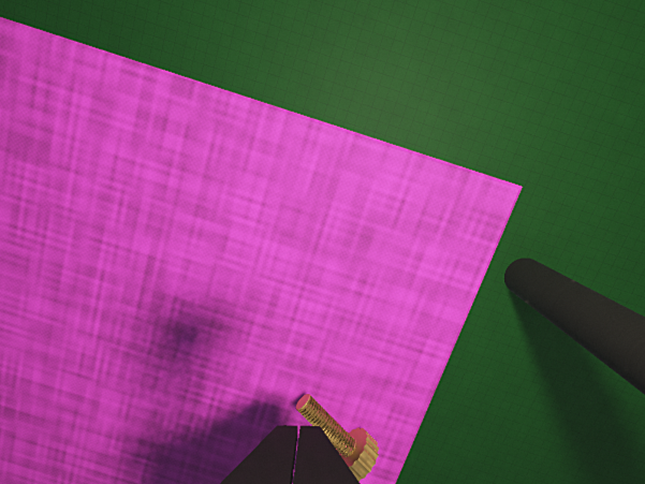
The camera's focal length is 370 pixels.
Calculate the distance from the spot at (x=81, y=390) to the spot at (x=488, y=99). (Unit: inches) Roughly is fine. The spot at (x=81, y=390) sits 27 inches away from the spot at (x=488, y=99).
27 inches, going by the figure you gave.
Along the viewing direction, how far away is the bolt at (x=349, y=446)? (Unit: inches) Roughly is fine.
The depth is 7 inches.
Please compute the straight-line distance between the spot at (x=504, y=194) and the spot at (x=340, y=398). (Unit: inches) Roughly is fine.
It comes to 5 inches.
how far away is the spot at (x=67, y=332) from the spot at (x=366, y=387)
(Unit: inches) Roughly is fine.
Straight line: 6 inches.
